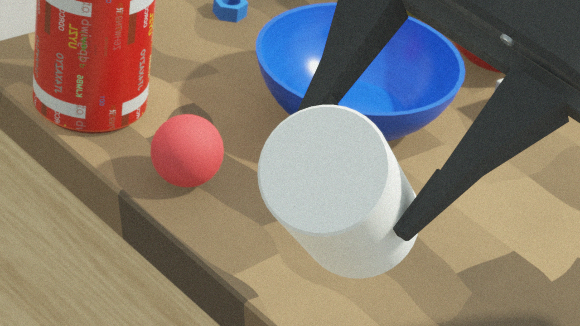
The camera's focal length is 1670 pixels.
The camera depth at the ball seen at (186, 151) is 892 mm.
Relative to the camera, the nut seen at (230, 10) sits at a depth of 1064 mm.
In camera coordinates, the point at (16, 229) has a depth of 2092 mm.
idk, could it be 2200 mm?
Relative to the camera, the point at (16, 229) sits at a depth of 2092 mm.
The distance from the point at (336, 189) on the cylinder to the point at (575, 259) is 424 mm.
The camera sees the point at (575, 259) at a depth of 907 mm.
